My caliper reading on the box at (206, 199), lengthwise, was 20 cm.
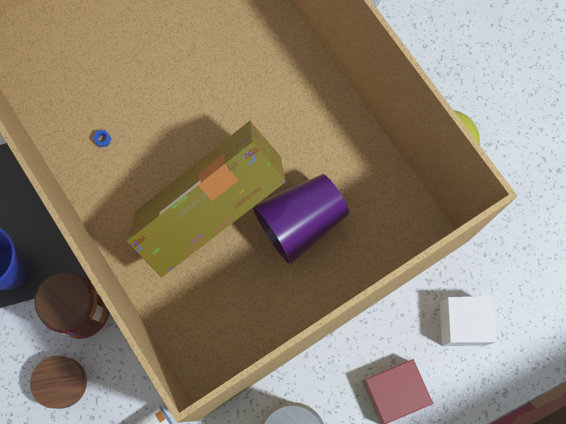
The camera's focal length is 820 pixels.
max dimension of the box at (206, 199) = 20 cm.
